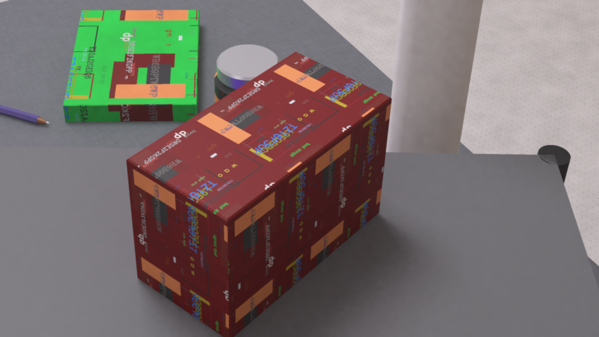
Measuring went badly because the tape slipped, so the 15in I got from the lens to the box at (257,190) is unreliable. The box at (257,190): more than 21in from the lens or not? no
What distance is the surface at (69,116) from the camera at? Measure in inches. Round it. 41
